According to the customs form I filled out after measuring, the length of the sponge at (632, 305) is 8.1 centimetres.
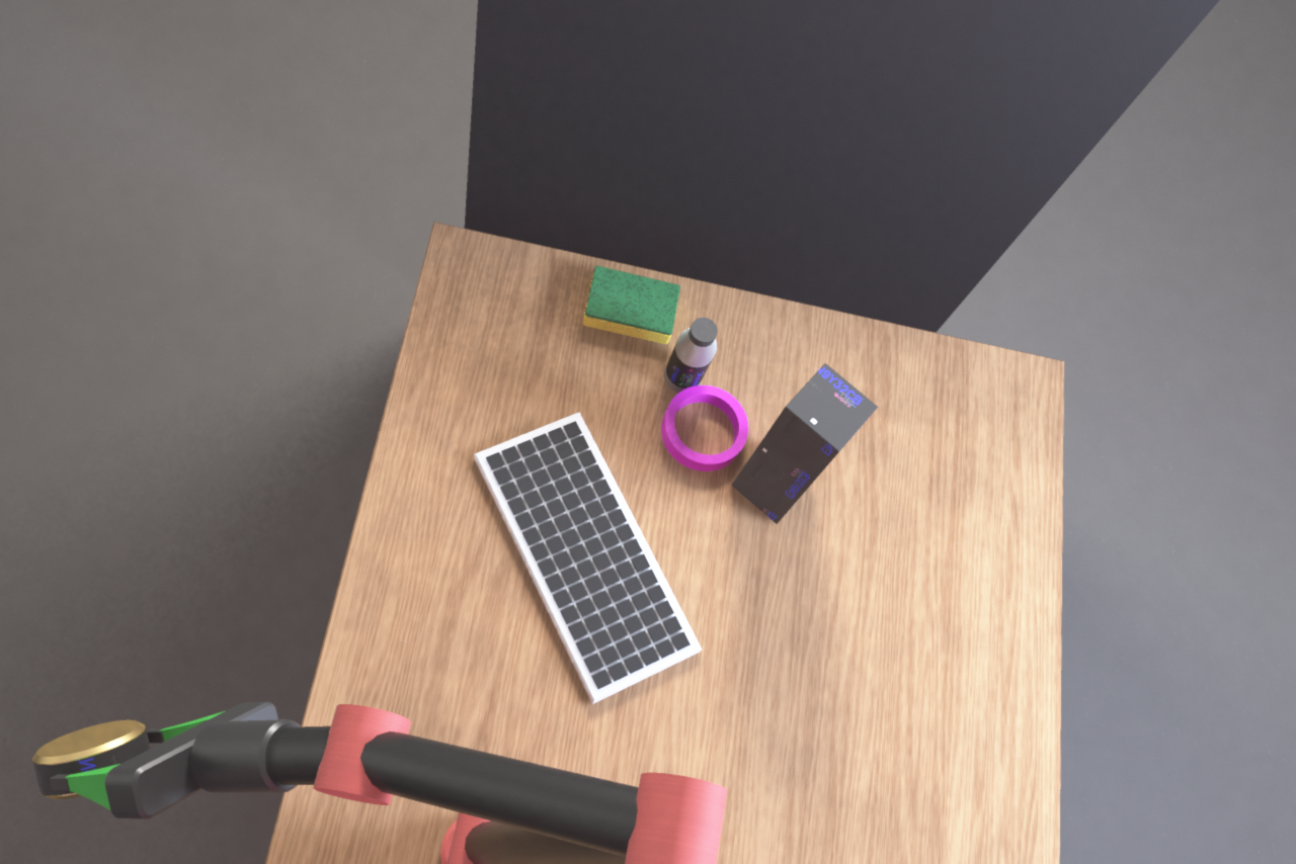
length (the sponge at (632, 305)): 8.1 centimetres
